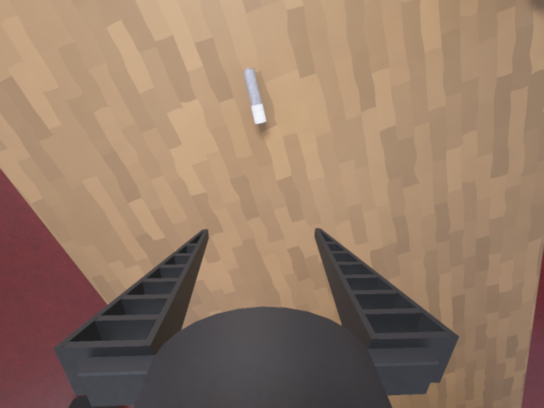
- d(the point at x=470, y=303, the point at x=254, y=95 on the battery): 384 millimetres
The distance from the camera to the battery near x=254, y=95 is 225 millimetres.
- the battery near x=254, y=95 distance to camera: 225 millimetres
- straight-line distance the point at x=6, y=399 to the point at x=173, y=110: 2303 millimetres
